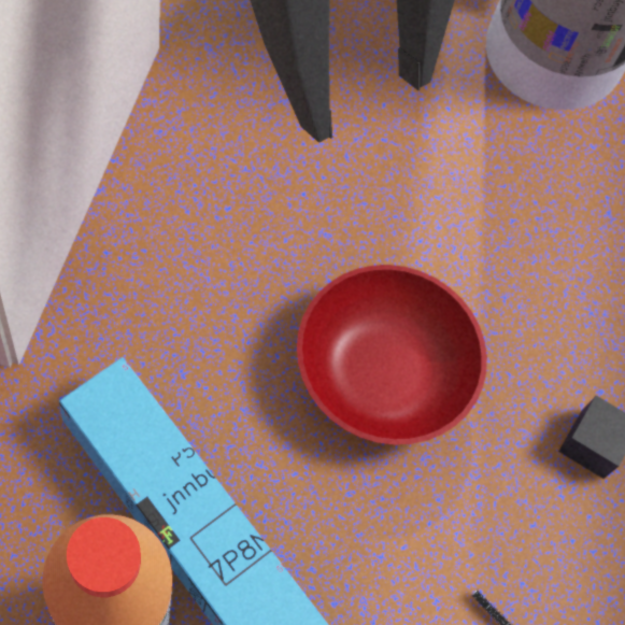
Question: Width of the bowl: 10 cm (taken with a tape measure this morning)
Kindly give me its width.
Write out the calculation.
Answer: Physical size ~ 10.0 cm (as stated)
No estimate is needed, so the answer is 10.0 cm.
